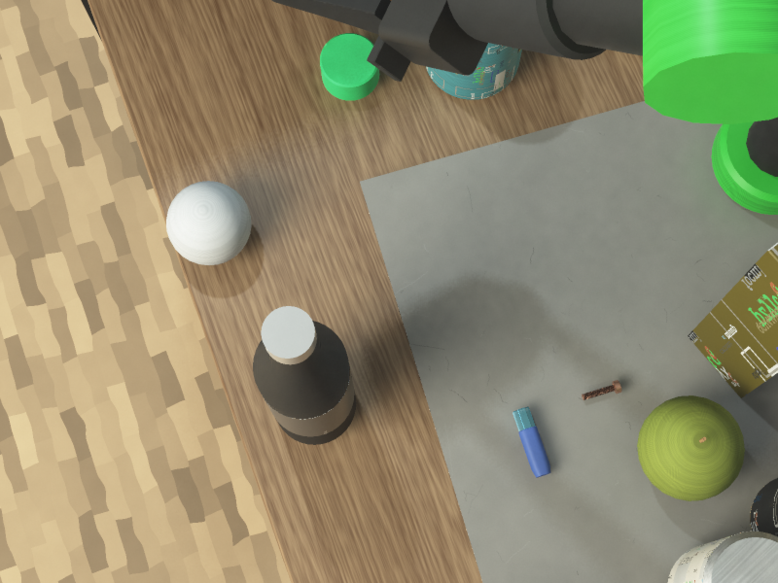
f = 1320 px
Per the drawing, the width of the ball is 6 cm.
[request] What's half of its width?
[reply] 3 cm
